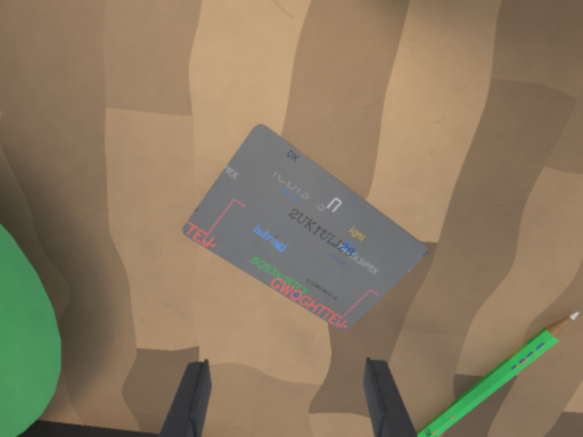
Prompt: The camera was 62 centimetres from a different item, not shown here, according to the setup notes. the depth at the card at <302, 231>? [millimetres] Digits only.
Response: 146

